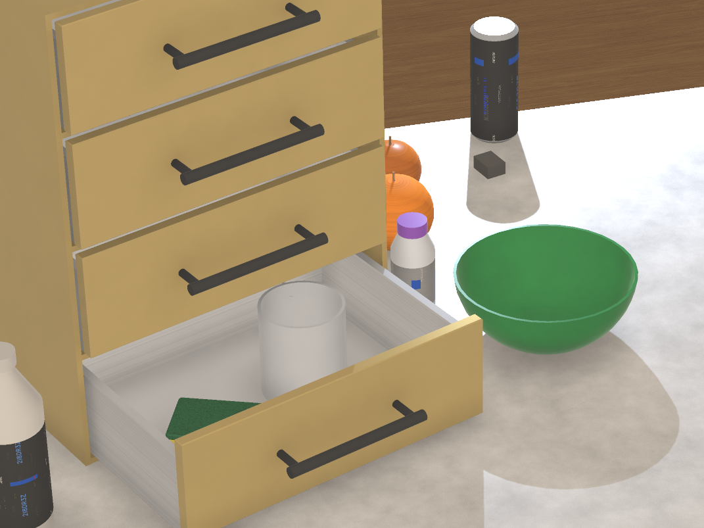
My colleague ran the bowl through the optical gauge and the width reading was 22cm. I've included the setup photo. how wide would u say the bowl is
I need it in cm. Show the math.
True size ≈ 22.0 cm (given)
So the width is 22.0 cm.
